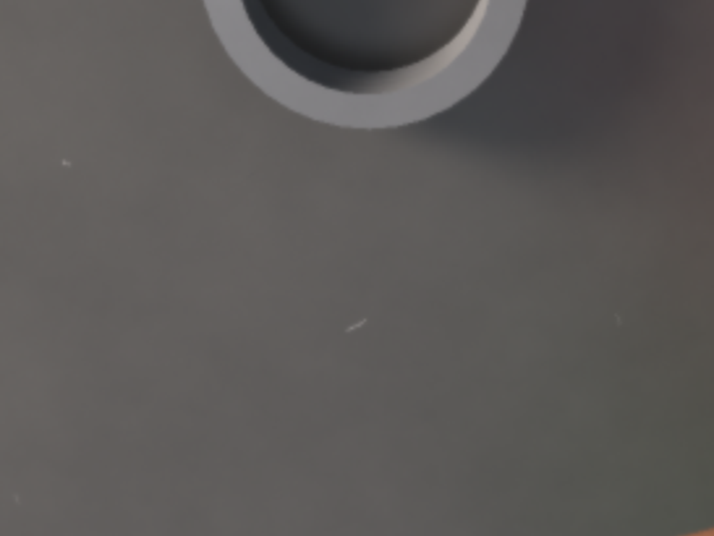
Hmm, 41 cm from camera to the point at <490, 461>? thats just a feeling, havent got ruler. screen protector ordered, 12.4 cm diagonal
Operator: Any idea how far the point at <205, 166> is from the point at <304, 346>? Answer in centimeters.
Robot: 7.7
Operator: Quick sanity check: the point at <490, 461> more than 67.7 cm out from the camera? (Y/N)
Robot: N
